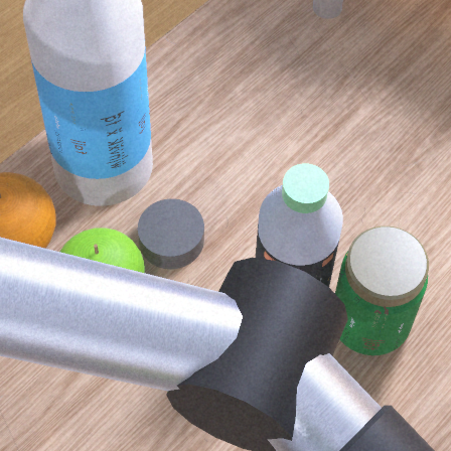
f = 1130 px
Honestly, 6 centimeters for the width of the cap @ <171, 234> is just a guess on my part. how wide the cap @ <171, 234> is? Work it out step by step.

Depth: about 83.7 cm
Edge pixels: (138, 233), (203, 233)
Apparent size = 203 - 138 = 65 px
Real size = depth * apparent size / focal length = 83.7 * 65 / 1130 = 4.8 cm
